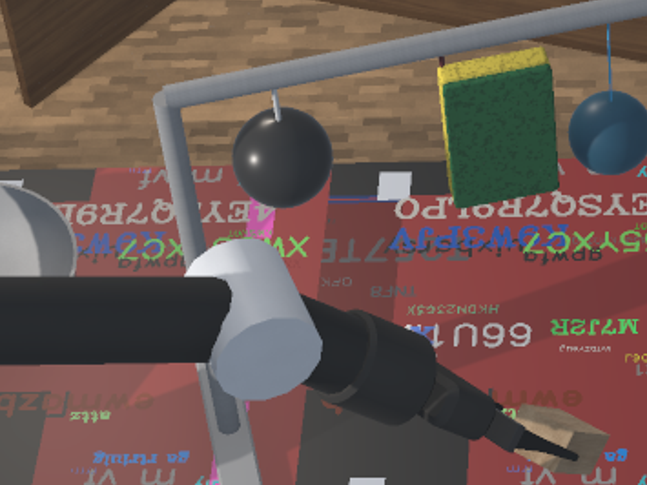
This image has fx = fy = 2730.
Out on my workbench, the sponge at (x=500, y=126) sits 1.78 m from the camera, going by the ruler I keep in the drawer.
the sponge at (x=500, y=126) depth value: 1.78 m
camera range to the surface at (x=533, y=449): 1.66 m
